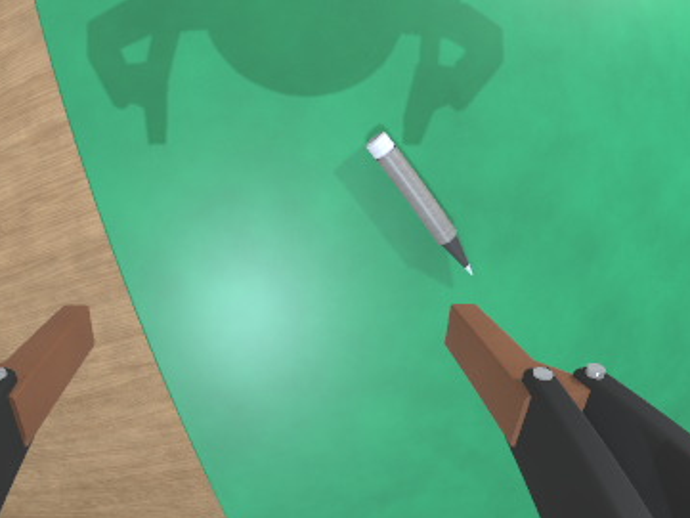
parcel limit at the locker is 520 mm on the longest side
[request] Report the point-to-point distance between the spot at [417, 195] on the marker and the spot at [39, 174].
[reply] Straight line: 1171 mm.
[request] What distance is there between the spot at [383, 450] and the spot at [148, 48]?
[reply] 259 mm
